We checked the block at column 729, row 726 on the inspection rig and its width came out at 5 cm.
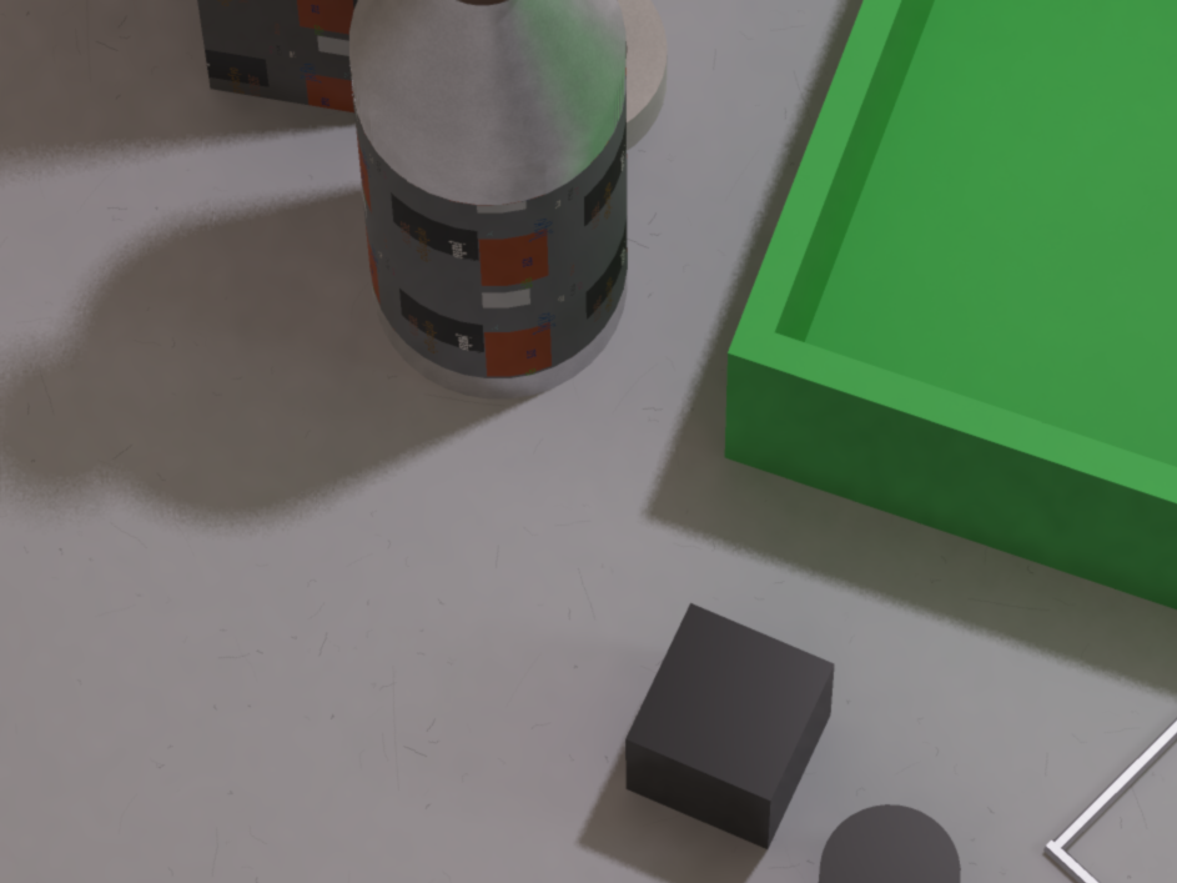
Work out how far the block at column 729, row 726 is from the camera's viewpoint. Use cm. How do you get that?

Physical size ≈ 5.0 cm, as given
Endpoints: (648, 691), (809, 760)
Apparent size = √((809 - 648)² + (760 - 691)²) = 175 px
Focal length ≈ 6780 px
Depth = focal length × physical size / apparent size = 6780 × 5.0 / 175 = 193.7 cm
